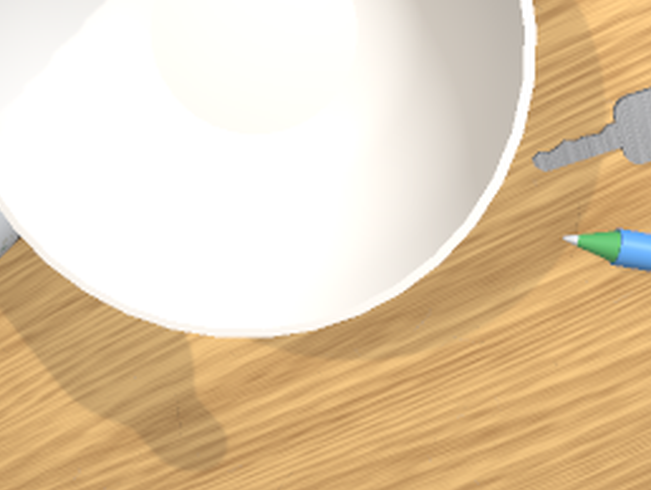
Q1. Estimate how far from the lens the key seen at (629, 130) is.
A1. 250 mm.

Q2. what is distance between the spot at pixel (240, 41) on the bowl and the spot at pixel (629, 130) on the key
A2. 132 mm.

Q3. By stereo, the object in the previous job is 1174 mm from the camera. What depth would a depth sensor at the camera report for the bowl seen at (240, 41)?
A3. 251 mm.

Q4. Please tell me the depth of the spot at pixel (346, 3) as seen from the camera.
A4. 243 mm.

